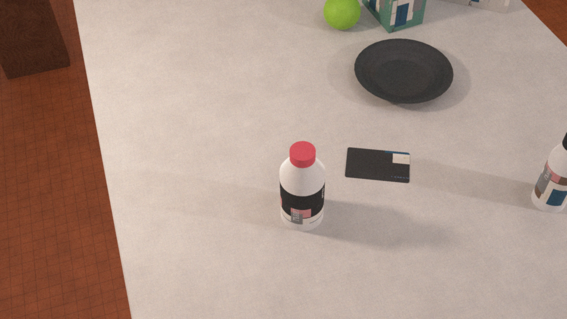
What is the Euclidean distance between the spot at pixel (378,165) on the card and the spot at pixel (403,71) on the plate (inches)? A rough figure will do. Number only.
8
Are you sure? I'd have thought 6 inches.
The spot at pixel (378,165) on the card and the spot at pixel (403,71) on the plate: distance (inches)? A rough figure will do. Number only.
8
